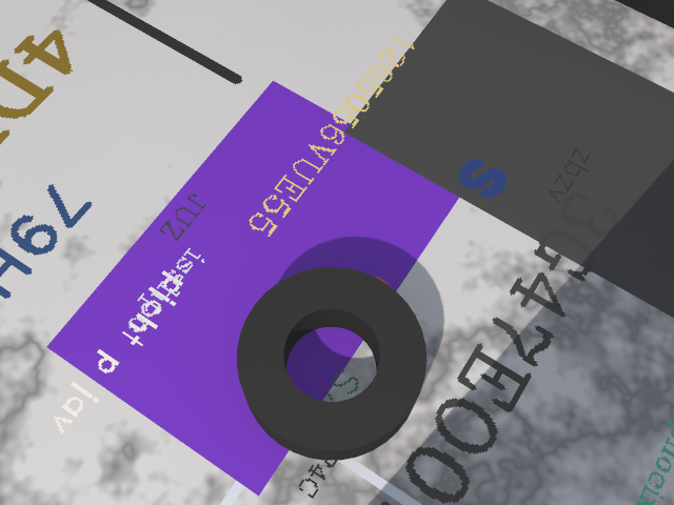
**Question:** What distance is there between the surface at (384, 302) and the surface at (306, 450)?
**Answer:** 56 millimeters.

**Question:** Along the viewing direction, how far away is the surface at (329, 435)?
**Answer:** 246 millimeters.

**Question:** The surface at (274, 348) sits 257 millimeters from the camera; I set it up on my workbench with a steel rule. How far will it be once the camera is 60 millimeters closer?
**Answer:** 197 millimeters.

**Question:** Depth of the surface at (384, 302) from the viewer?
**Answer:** 264 millimeters.

